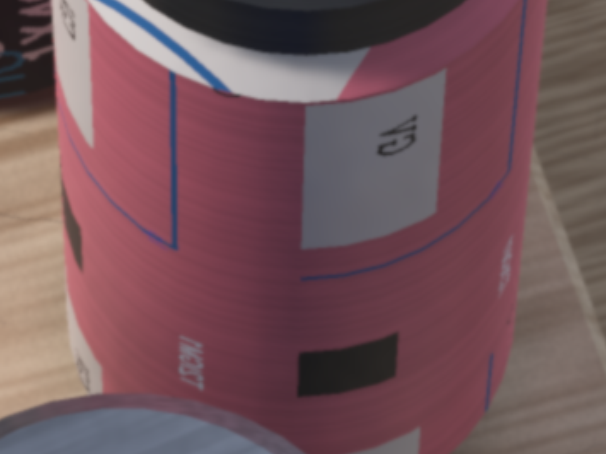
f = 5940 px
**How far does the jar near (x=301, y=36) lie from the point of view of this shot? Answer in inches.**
27.9 in or so.

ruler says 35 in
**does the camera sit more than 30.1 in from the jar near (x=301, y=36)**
Yes.

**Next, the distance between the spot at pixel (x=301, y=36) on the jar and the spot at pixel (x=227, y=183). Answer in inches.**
I get 1.8 in.

